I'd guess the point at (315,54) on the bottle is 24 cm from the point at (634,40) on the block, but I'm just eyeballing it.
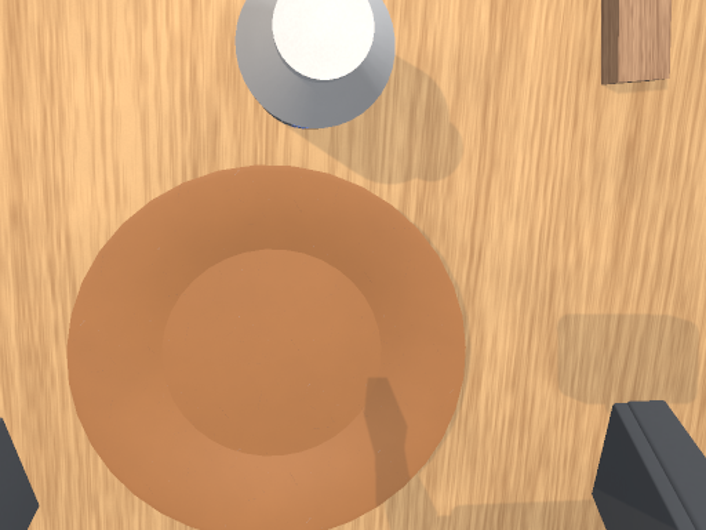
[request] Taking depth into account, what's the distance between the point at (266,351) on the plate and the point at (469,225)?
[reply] Roughly 13.3 cm in a straight line.
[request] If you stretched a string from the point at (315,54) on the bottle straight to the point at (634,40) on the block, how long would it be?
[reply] I'd say 21.2 cm.
